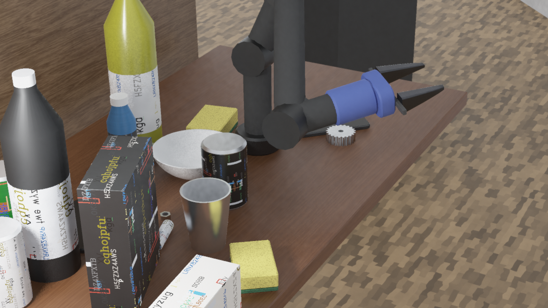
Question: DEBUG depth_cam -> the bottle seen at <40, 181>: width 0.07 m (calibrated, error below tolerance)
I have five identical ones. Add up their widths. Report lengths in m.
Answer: 0.35

